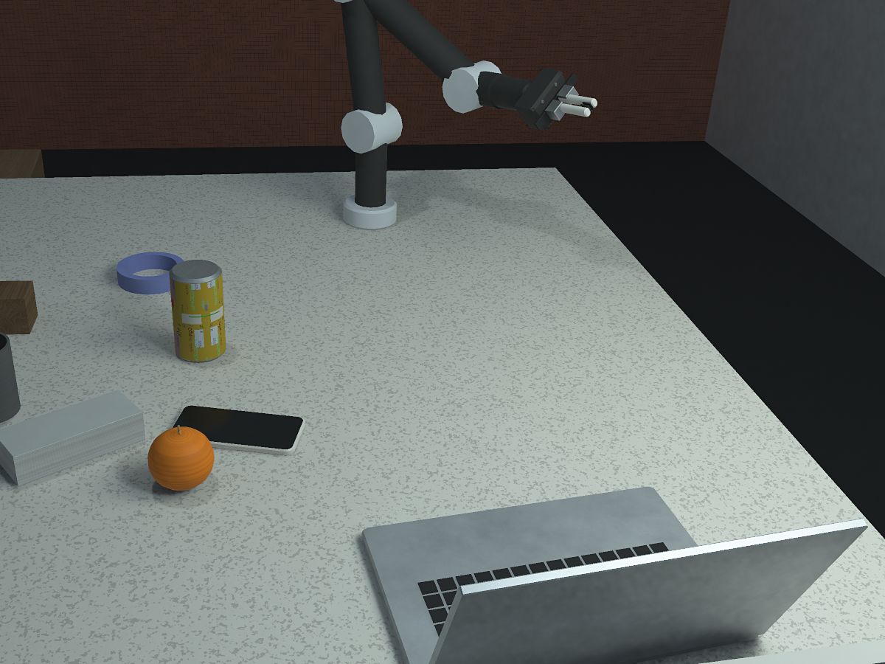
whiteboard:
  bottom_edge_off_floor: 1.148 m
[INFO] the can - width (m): 0.065
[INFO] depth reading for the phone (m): 1.202
